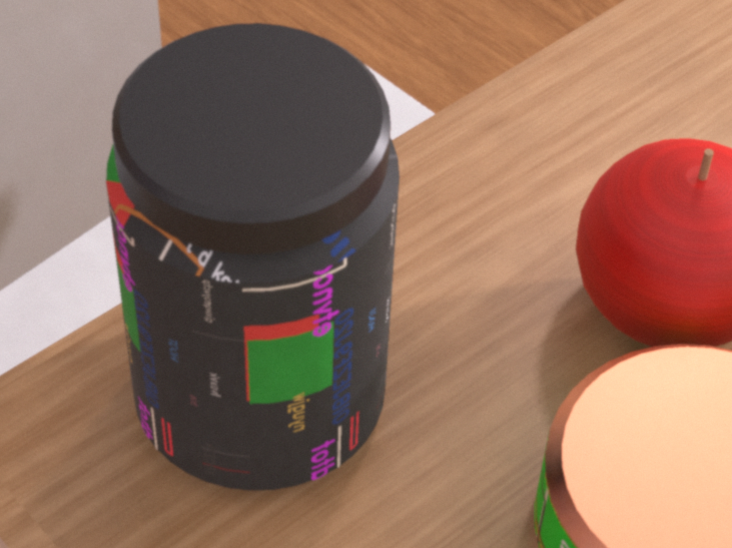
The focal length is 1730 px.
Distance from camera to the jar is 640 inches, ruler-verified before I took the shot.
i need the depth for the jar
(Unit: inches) I think there's been a mix-up: it looks like 15.8 inches, not 640 inches.
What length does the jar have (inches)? 5 inches
